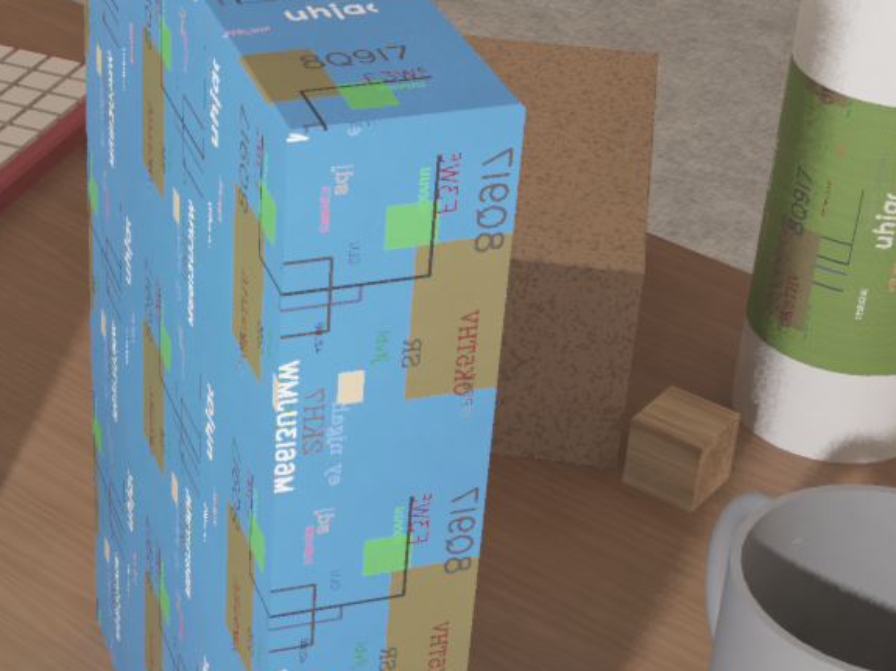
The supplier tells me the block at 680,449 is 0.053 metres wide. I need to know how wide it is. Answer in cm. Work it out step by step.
Physical span ≈ 5.3 cm (given)
Answer: 5.3 cm
